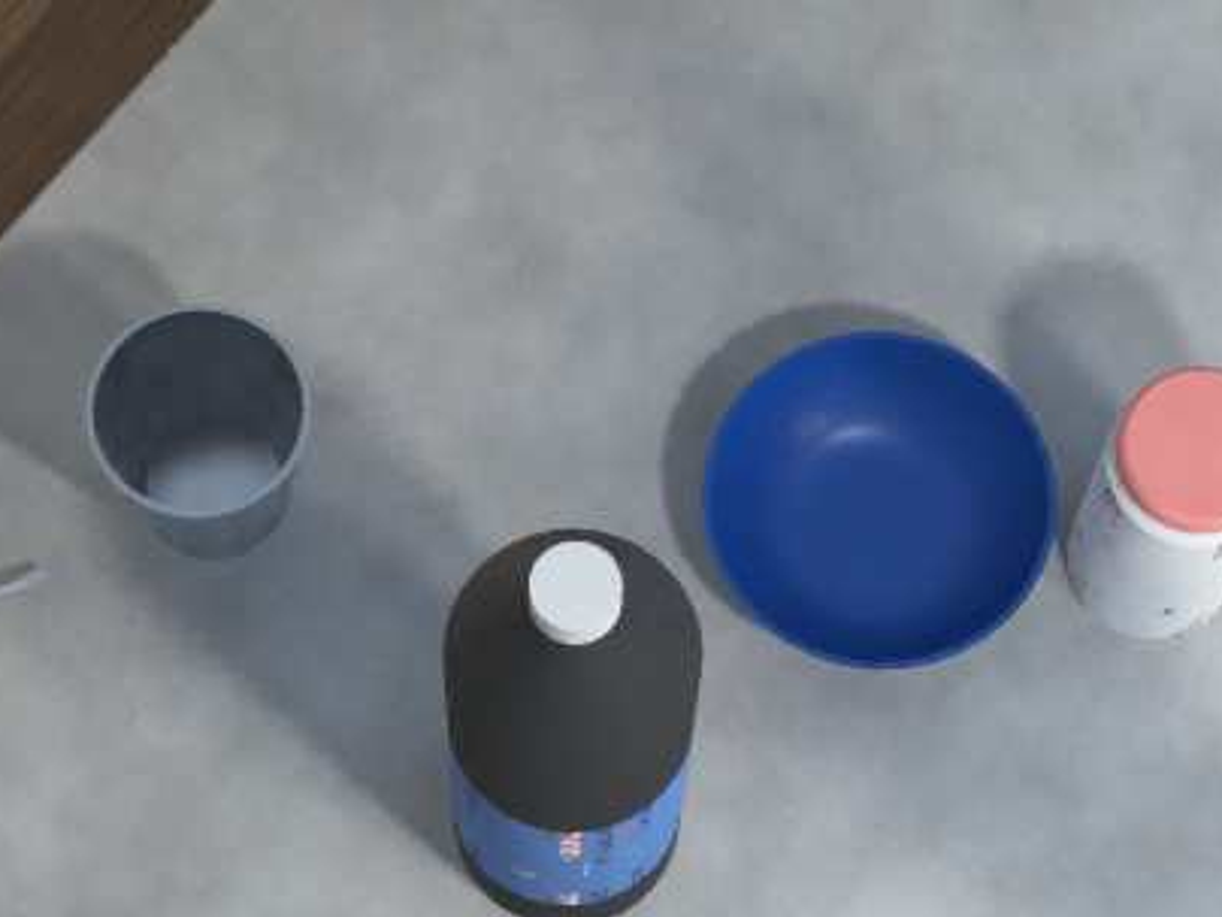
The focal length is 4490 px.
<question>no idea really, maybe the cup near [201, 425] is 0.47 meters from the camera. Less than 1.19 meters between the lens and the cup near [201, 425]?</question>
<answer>Nope.</answer>
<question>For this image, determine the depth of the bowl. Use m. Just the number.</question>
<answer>1.77</answer>
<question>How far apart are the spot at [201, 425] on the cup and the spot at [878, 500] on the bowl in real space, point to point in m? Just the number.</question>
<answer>0.27</answer>
